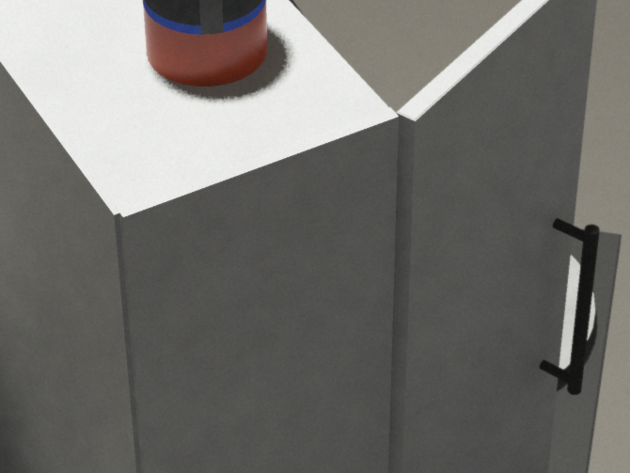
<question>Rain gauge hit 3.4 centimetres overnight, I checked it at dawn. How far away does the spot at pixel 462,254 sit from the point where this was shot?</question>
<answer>144 centimetres</answer>
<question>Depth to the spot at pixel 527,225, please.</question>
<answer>151 centimetres</answer>
